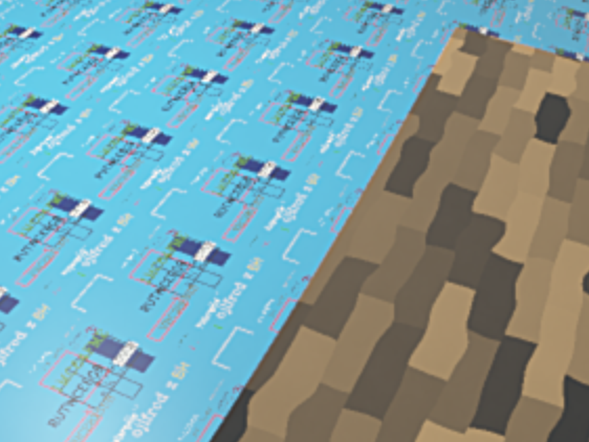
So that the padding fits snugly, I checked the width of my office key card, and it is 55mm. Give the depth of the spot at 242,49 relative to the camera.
about 2415mm

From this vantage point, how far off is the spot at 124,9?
about 2589mm

